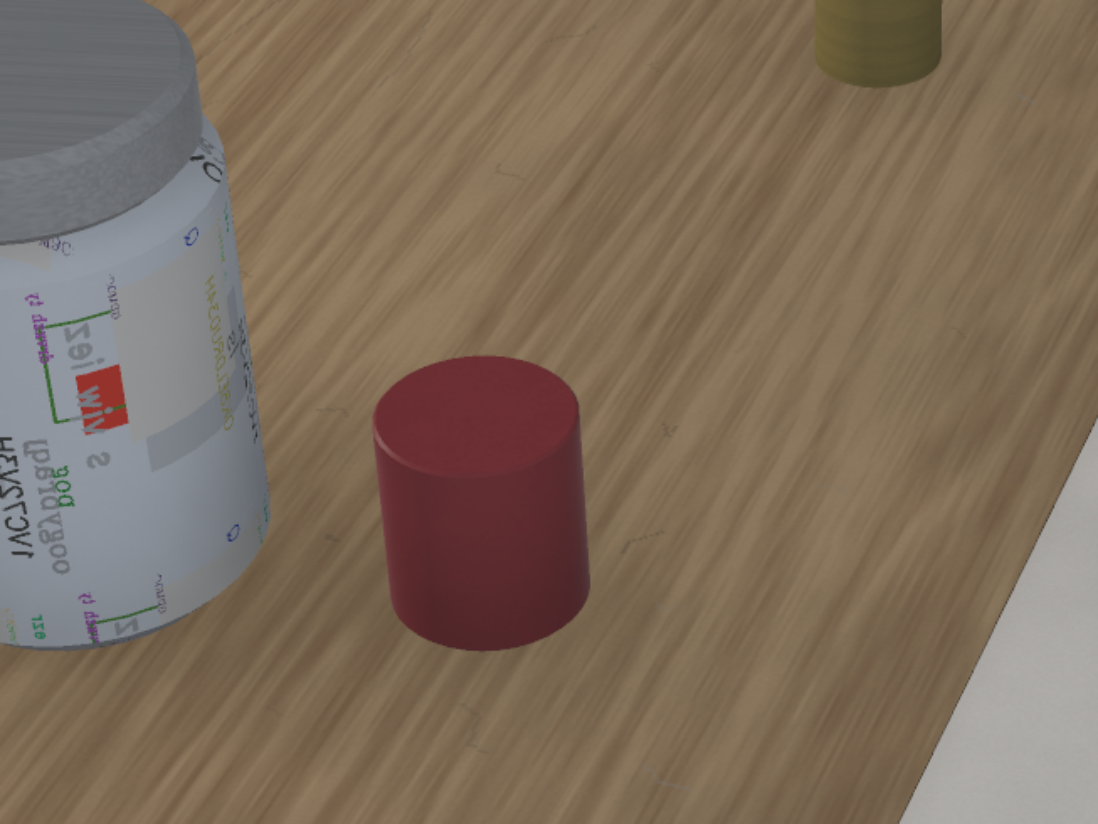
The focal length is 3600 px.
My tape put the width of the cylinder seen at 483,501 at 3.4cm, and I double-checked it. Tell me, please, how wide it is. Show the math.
True span = 3.4 cm (given)
There's nothing to calculate: the width is 3.4 cm.
